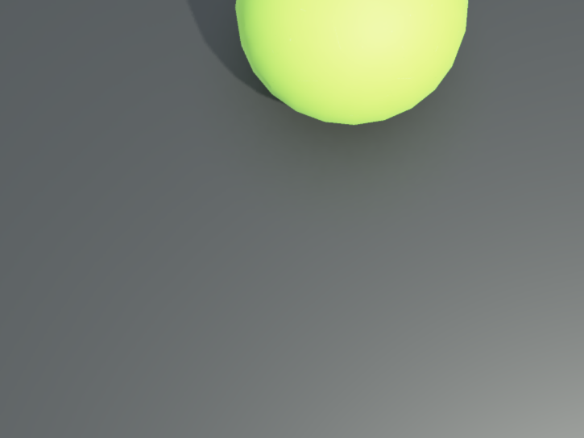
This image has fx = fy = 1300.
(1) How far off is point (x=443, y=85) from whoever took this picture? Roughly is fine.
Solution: Its depth is about 50 cm.
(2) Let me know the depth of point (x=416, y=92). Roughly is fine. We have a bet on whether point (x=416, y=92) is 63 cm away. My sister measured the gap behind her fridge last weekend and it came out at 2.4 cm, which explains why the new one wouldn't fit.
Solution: 45 cm, roughly.
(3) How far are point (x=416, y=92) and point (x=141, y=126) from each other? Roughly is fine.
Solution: Looks like 11 cm.
